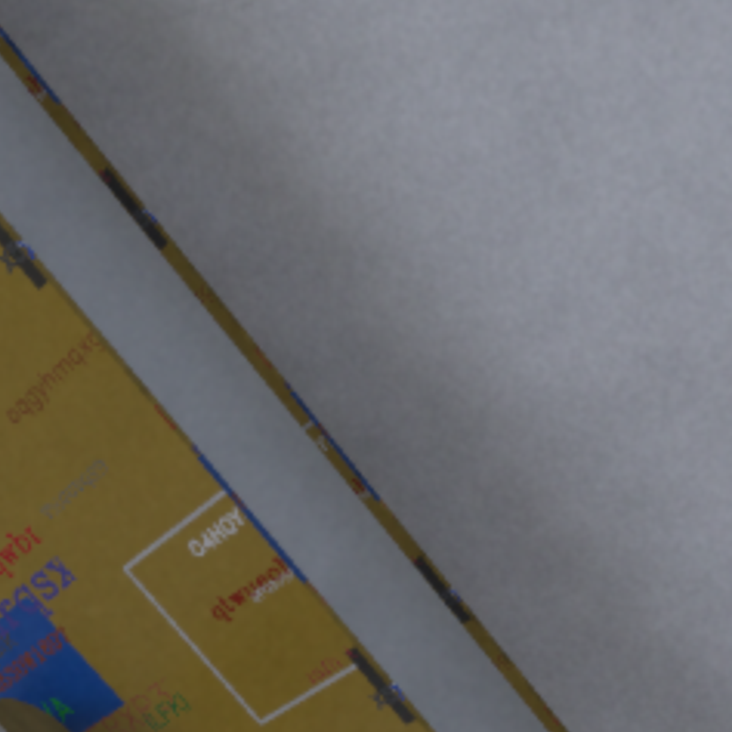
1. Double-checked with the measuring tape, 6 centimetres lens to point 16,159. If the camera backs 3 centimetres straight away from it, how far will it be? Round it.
Going by the figure you gave, it's 9 centimetres.
